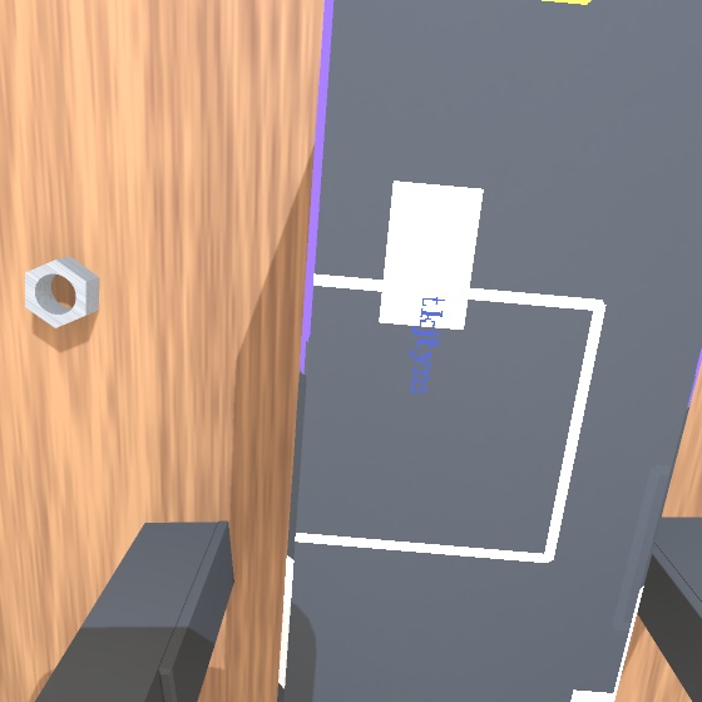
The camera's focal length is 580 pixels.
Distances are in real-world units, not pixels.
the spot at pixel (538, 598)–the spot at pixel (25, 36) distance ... 10.3 centimeters
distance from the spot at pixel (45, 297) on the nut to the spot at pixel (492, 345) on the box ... 7.6 centimeters
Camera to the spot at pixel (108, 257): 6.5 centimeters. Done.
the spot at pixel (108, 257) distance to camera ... 6.5 centimeters
